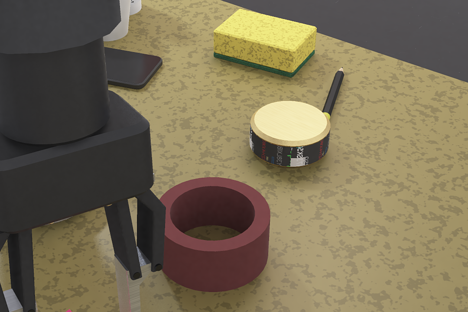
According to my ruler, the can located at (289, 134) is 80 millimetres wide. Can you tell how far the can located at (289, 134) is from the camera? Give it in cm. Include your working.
Actual span ≈ 8.0 cm (your figure)
Edges: (250, 133), (329, 136)
Span in pixels = √((329 − 250)² + (136 − 133)²) = 79 px
Focal length ≈ 830 px
Depth = focal length × actual span / span in pixels = 830 × 8.0 / 79 = 84.1 cm
